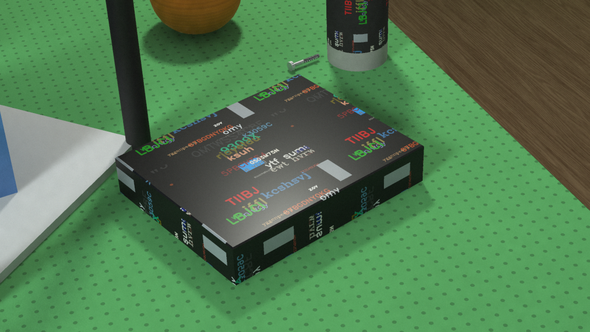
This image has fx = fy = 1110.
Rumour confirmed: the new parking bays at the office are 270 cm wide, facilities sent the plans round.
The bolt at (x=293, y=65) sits 80.8 cm from the camera.
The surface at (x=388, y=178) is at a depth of 67 cm.
